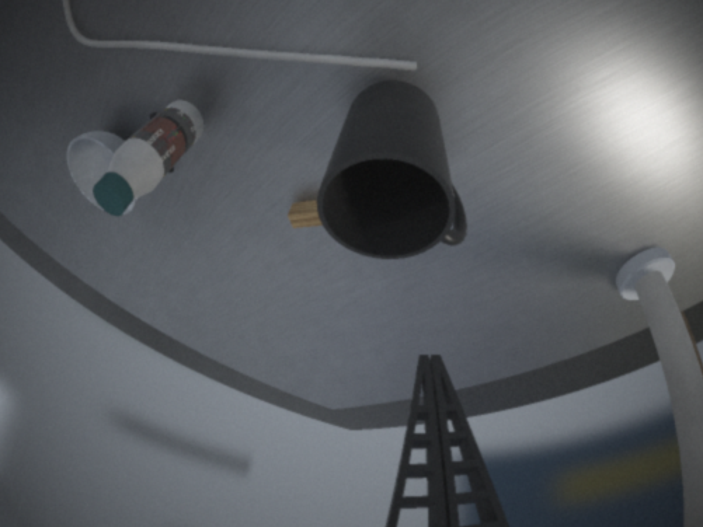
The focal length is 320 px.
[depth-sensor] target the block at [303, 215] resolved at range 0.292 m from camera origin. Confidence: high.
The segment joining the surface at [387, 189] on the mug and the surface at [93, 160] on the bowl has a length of 0.331 m.
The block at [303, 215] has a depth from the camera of 0.292 m.
